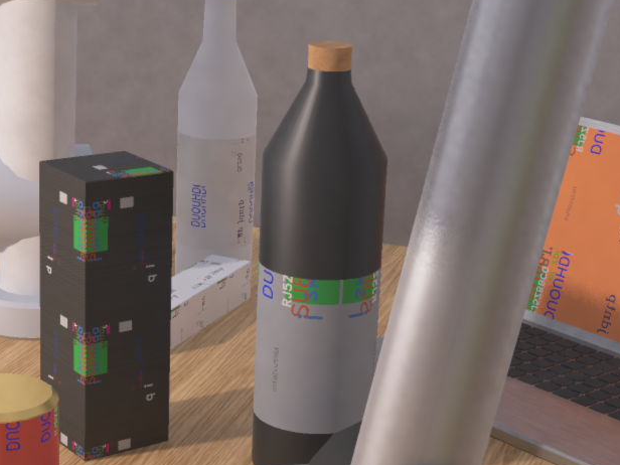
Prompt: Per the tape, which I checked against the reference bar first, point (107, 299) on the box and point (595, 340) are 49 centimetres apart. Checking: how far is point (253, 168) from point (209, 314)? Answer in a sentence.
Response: Taking depth into account, point (253, 168) and point (209, 314) are 17.1 centimetres apart.

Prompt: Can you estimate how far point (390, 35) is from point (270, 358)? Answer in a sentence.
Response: From point (270, 358) to point (390, 35) it is 306.1 centimetres.

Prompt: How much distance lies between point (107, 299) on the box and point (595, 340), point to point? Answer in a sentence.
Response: A string stretched from point (107, 299) on the box to point (595, 340) would measure 49 centimetres.

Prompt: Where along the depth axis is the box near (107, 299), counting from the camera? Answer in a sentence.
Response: The z-distance from the camera to the box near (107, 299) is 114.3 centimetres.

